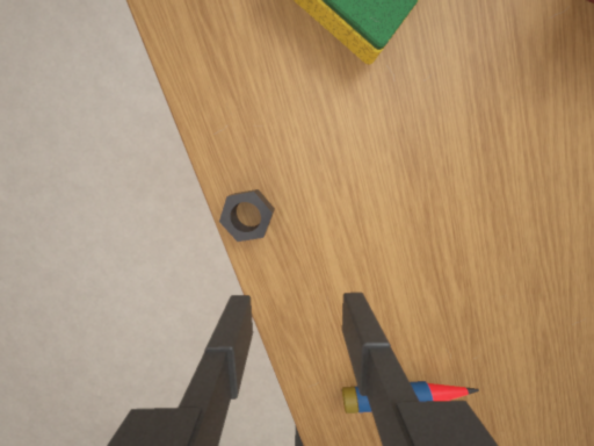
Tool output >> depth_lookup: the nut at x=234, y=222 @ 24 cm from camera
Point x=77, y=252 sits 166 cm from the camera.
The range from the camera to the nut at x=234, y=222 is 24 cm.
